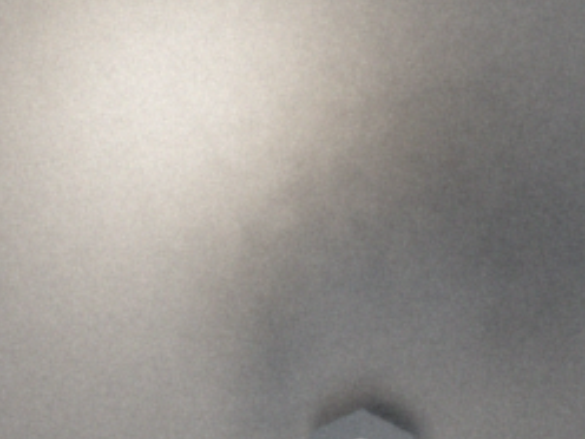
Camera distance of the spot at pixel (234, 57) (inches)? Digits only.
6.1
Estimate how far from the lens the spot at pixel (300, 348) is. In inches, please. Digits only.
6.9
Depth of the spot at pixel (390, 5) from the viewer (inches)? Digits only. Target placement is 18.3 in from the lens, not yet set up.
5.9
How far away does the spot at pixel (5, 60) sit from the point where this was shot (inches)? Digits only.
6.3
